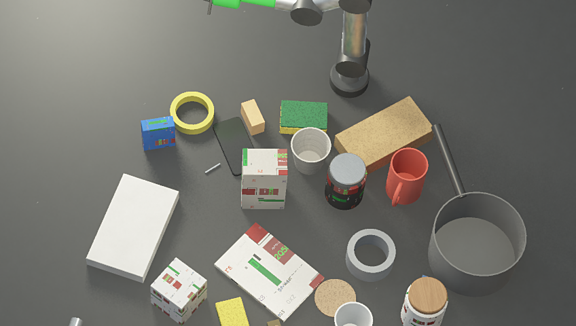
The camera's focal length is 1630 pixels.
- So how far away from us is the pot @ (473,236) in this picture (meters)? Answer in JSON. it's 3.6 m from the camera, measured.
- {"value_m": 3.6}
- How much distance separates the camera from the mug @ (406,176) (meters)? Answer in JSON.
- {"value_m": 3.66}
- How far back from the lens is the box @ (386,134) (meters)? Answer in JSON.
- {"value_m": 3.66}
